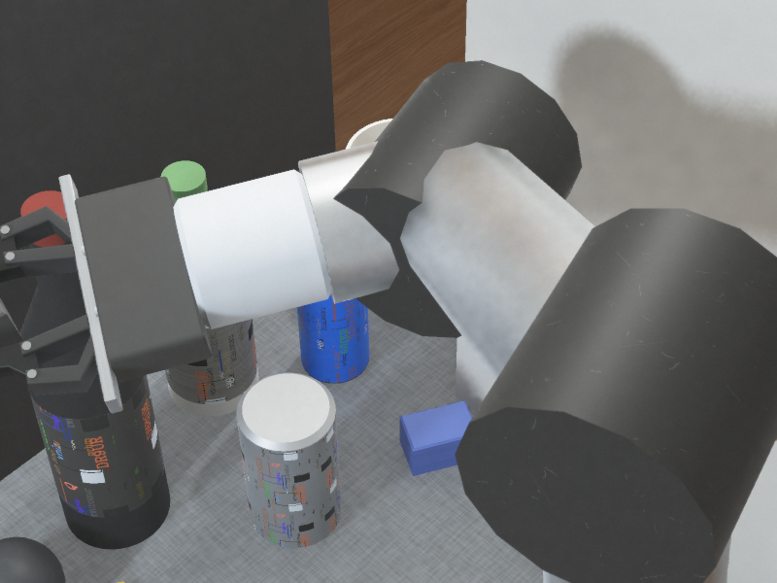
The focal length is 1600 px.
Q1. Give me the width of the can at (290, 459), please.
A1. 6.4 centimetres

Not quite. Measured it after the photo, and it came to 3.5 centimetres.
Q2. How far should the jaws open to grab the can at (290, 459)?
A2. 3.5 centimetres

